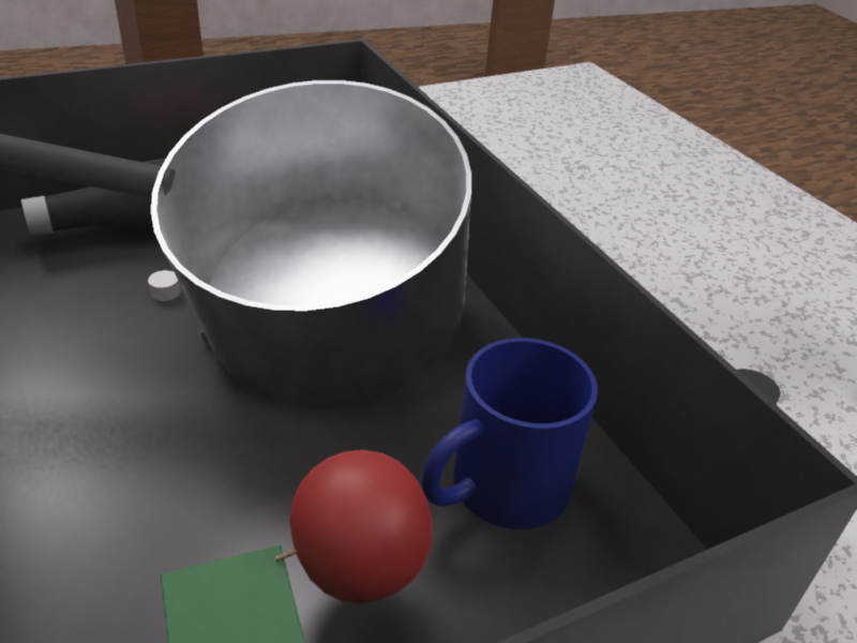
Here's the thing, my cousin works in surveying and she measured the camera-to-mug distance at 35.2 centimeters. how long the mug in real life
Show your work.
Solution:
Depth ≈ 35.2 cm (as stated)
Edges: (484, 520), (545, 341)
Span in pixels = sqrt((545 - 484)^2 + (520 - 341)^2) = 189 px
Focal length ≈ 810 px
True span = depth * span in pixels / focal length = 35.2 * 189 / 810 = 8.2 cm
